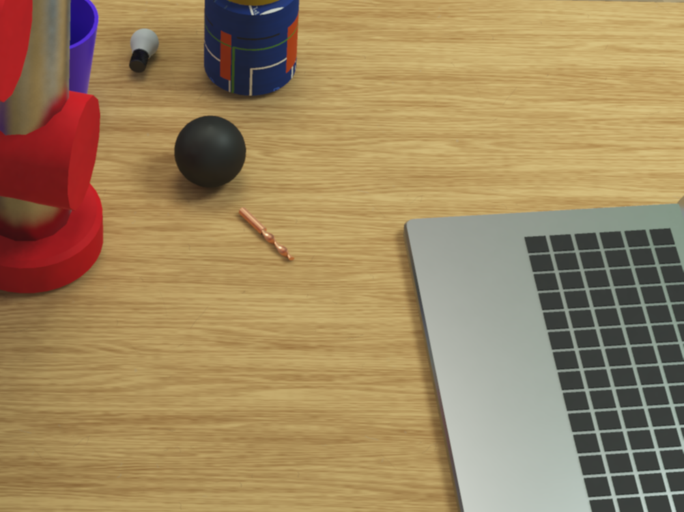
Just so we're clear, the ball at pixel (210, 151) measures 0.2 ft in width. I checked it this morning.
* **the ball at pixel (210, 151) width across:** 0.2 ft.
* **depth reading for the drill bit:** 6.8 ft.
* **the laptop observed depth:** 6.4 ft.
